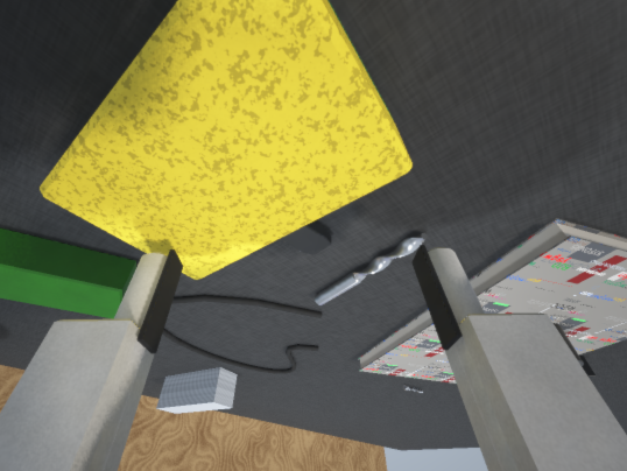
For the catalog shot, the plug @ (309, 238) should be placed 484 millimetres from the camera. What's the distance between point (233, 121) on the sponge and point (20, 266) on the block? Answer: 154 millimetres
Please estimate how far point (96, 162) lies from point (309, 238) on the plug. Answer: 92 millimetres
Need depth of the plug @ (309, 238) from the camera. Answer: 143 millimetres
